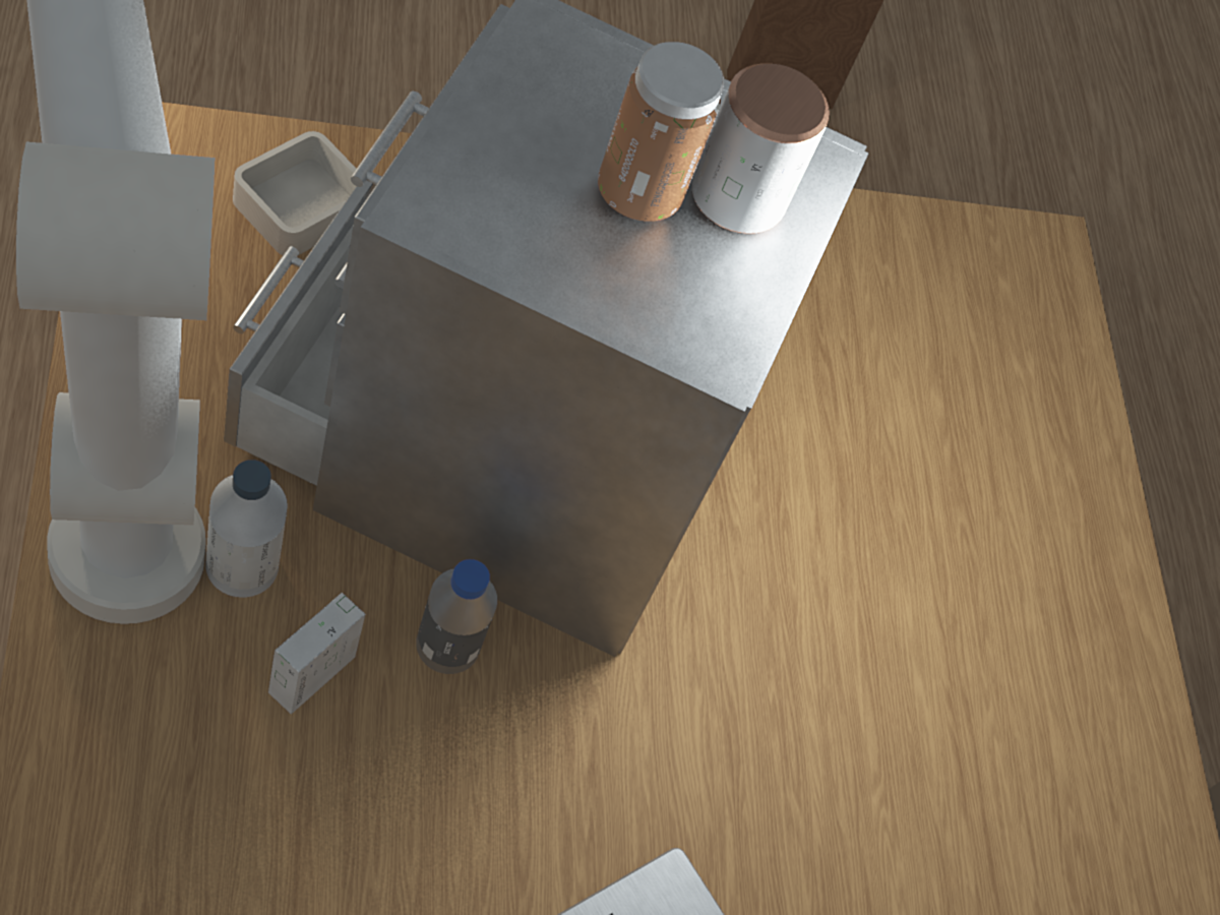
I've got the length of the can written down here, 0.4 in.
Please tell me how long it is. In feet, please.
0.4 in can't be right. It looks like about 0.4 ft.
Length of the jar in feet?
It measures roughly 0.4 ft.
